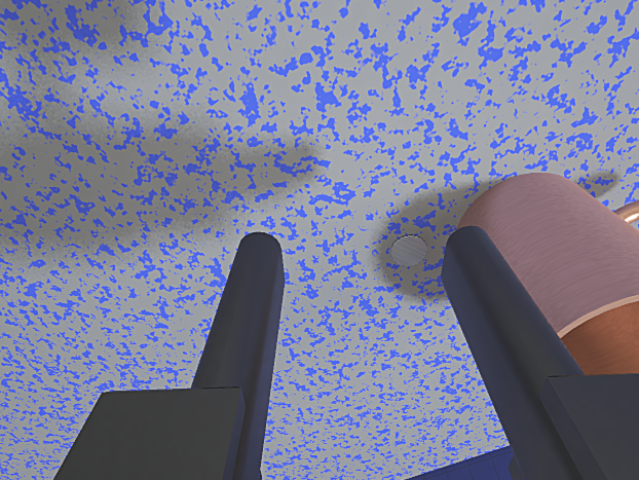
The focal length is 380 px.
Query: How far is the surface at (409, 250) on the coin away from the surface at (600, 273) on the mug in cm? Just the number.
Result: 11
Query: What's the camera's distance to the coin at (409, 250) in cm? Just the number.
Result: 23.6
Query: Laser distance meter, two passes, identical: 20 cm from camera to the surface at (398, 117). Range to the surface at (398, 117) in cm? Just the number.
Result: 20
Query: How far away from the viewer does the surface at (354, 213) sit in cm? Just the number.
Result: 23.1
